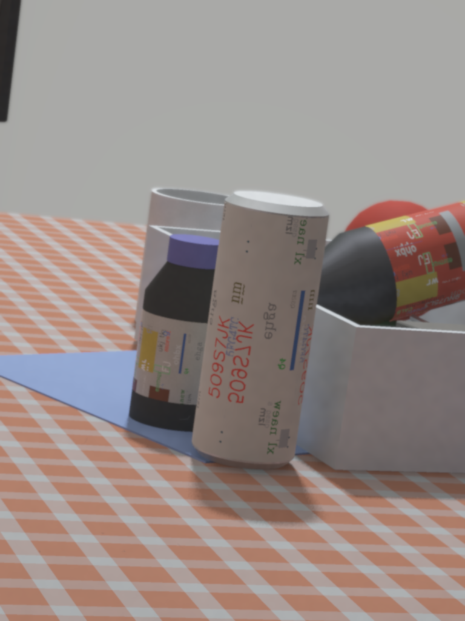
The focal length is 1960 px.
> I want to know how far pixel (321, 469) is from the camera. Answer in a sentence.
The distance from the camera to pixel (321, 469) is 1005 mm.
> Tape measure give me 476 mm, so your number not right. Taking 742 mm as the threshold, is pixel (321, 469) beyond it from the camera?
no
